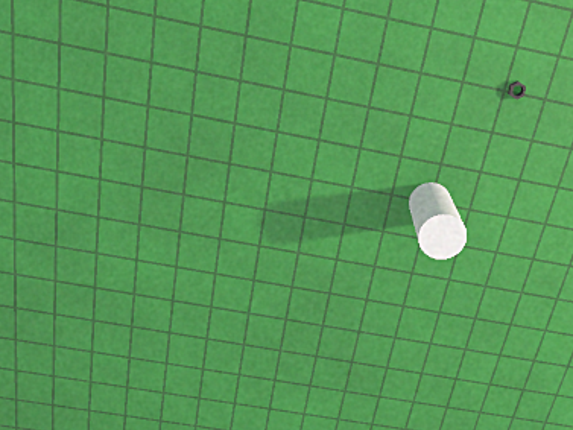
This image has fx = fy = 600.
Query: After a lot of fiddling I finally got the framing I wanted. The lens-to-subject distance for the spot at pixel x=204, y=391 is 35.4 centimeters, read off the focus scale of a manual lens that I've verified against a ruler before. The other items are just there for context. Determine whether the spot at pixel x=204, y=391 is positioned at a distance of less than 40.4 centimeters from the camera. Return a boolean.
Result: true
